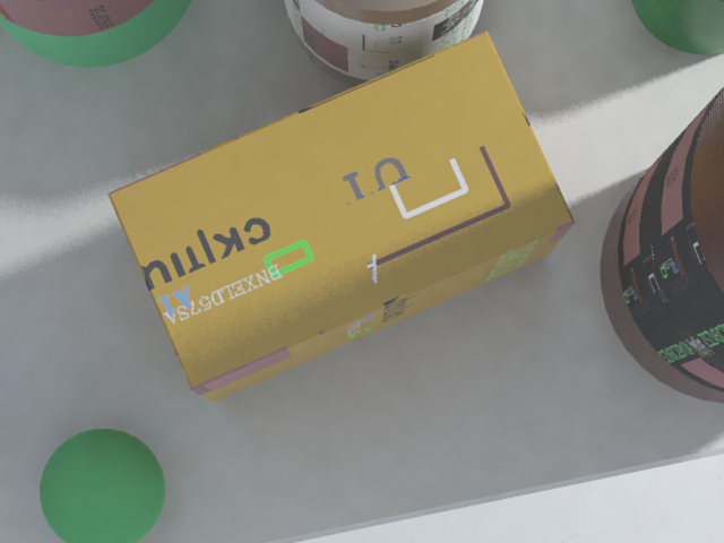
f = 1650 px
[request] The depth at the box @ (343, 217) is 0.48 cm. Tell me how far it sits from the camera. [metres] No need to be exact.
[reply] Roughly 0.48 meters. The 0.48 cm figure must have the wrong number or unit.
